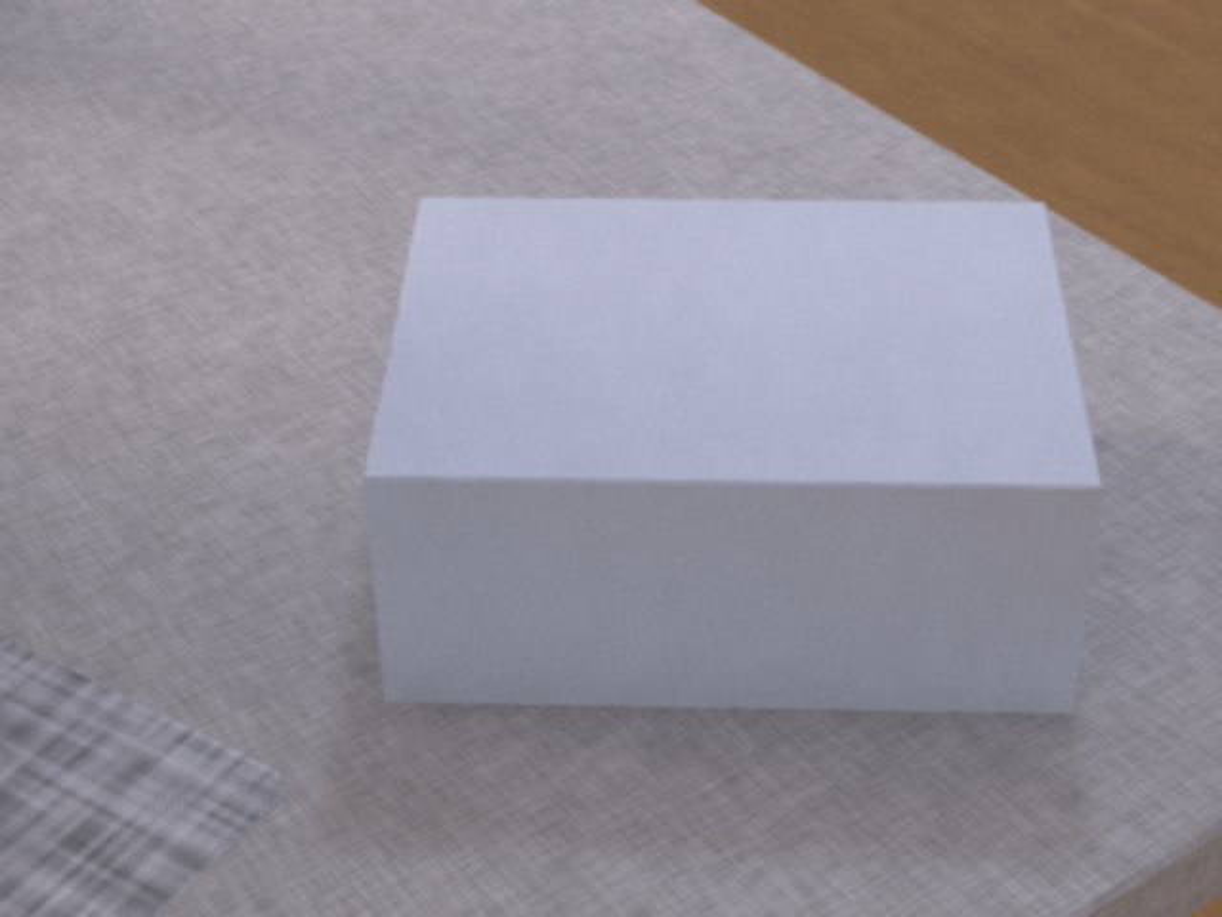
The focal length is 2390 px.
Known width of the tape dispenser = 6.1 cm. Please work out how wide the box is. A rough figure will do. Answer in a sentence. I'd put it at 18 cm.
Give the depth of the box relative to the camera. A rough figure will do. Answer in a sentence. It's roughly 59 cm from the lens.
